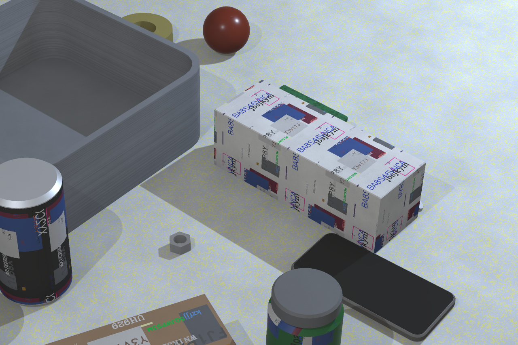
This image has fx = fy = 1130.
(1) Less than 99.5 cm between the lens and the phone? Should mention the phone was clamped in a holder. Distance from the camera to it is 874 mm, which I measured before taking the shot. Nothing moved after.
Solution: Yes.
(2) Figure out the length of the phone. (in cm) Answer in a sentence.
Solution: It's 12.2 cm long.
